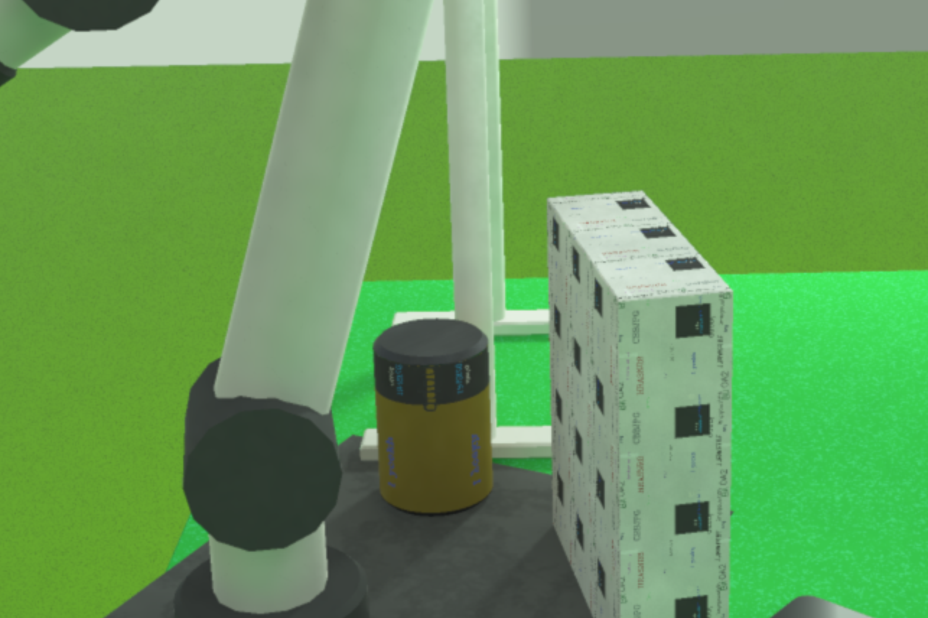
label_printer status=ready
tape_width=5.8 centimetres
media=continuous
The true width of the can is 7.1 centimetres.
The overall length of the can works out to 12.6 centimetres.
